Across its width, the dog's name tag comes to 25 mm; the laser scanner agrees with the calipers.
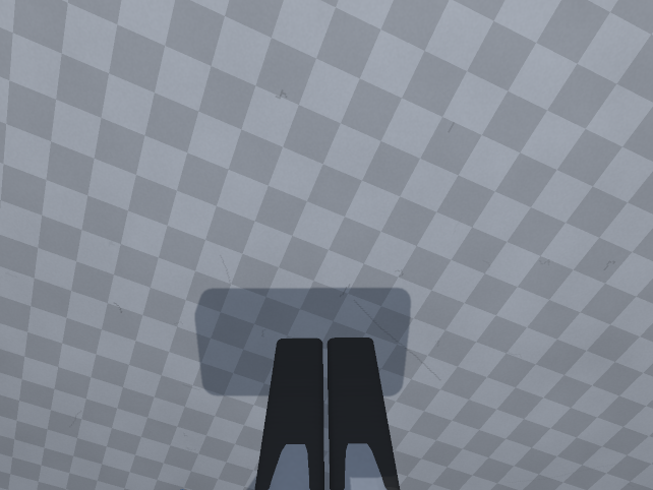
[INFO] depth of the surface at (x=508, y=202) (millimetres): 126
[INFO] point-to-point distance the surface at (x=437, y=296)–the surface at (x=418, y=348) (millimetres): 23
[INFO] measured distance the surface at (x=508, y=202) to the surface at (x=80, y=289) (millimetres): 143
